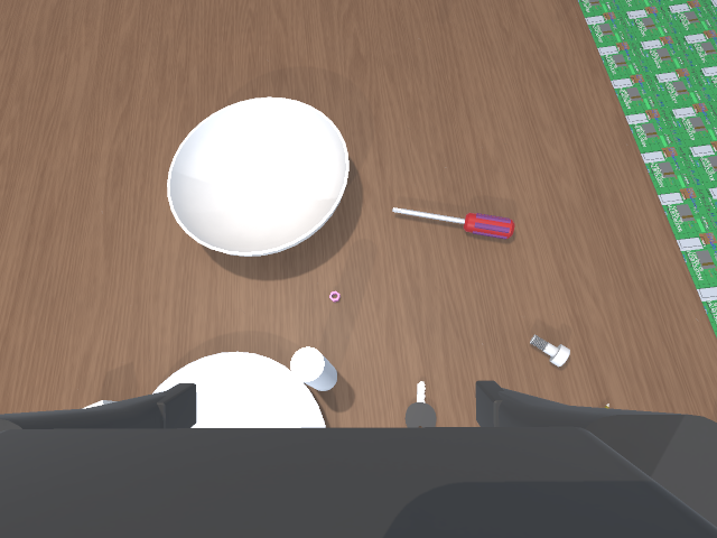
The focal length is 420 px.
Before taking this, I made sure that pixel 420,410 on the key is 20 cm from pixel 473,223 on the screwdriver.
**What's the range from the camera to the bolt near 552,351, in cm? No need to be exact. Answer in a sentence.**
In camera coordinates, the bolt near 552,351 has a depth of 40 cm.

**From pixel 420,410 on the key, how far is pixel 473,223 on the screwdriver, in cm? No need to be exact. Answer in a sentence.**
Taking depth into account, pixel 420,410 on the key and pixel 473,223 on the screwdriver are 20 cm apart.

